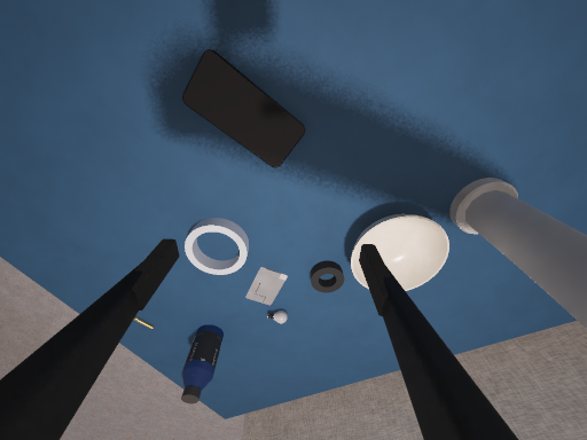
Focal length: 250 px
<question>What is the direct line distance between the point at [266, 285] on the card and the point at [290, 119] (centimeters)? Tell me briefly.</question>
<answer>30 cm or so.</answer>
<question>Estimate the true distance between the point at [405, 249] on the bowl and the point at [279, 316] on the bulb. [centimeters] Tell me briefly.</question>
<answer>Roughly 26.8 cm.</answer>
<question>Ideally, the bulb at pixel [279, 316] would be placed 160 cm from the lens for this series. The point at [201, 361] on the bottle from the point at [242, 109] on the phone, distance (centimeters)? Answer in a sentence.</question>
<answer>It comes to 43.8 cm.</answer>
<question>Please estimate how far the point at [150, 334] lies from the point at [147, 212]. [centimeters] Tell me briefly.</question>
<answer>Around 30.6 cm.</answer>
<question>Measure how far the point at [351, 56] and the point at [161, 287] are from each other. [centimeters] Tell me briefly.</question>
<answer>Close to 48.6 cm.</answer>
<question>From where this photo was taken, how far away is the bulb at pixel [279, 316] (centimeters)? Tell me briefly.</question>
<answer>Roughly 48.9 cm.</answer>
